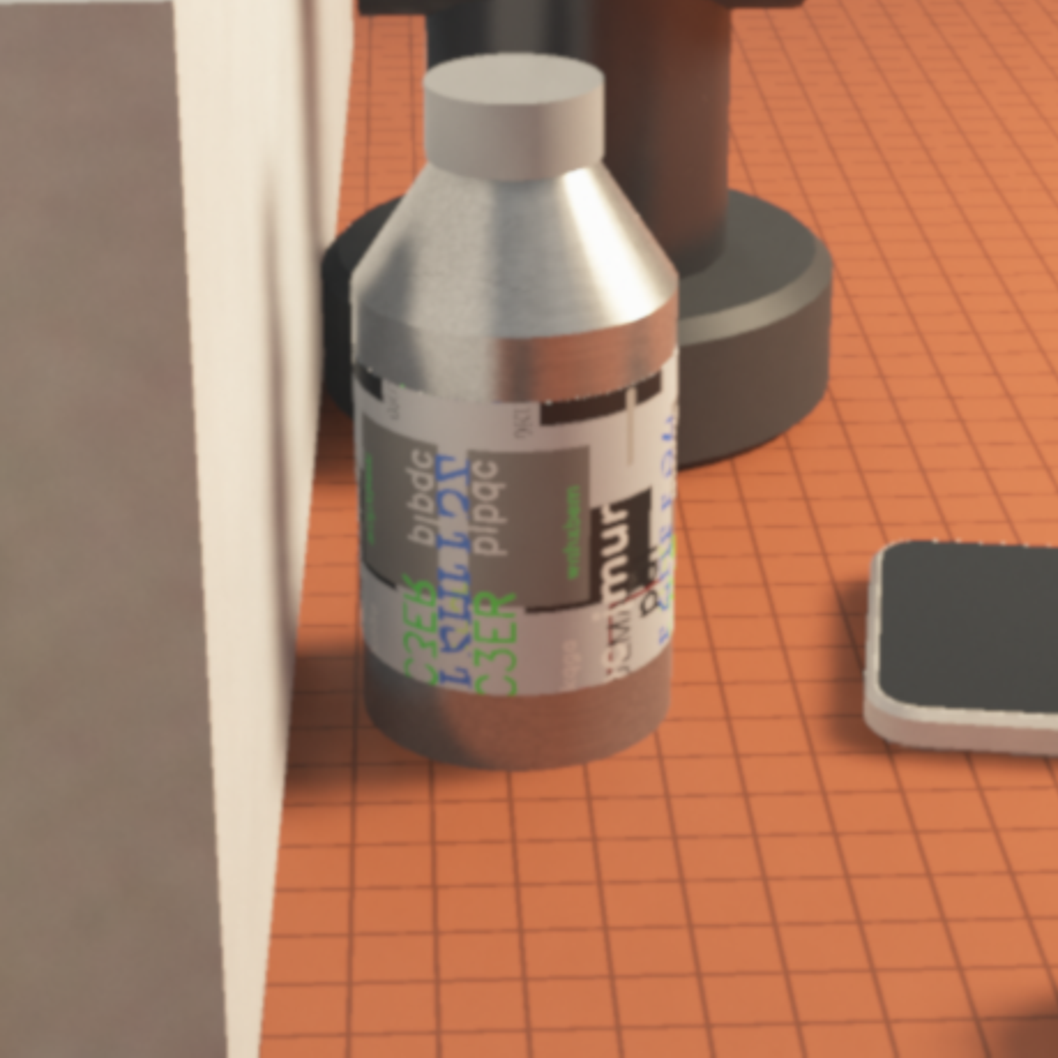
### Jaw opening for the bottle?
0.054 meters

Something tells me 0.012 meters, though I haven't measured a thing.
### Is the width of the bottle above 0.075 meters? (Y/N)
N

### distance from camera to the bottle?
0.472 meters

